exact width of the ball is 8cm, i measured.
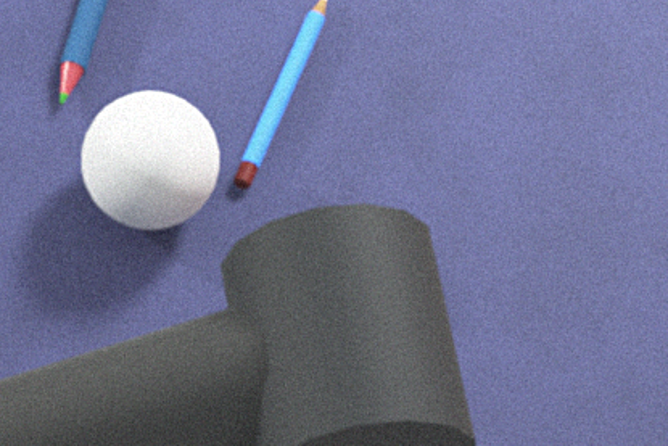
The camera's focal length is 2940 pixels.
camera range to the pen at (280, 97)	183cm
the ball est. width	8cm
